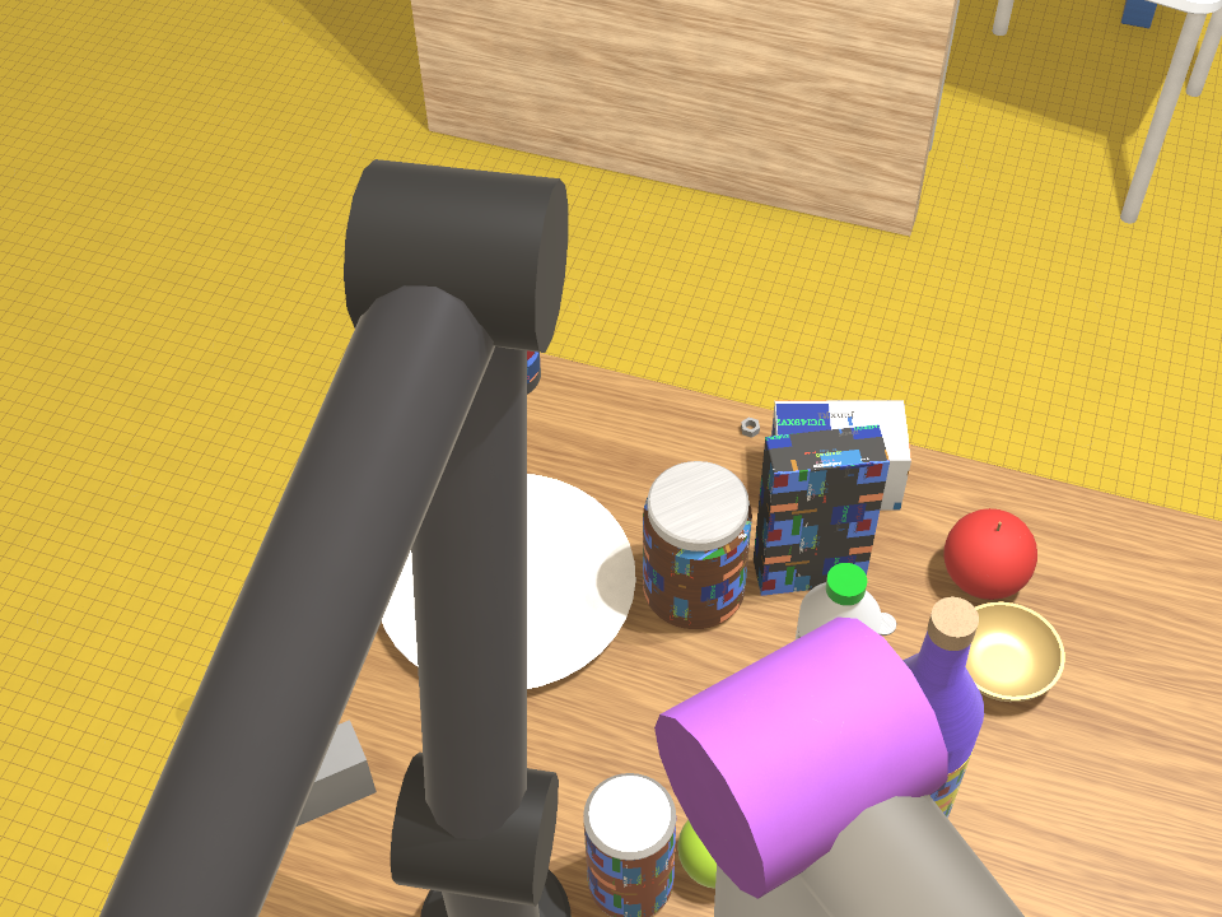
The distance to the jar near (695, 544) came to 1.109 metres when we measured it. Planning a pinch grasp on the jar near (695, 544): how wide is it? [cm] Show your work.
Depth = 110.9 cm (as stated)
Edges: (643, 545), (749, 545)
Apparent size = 749 - 643 = 106 px
Focal length ≈ 1570 px
True size = depth * apparent size / focal length = 110.9 * 106 / 1570 = 7.5 cm
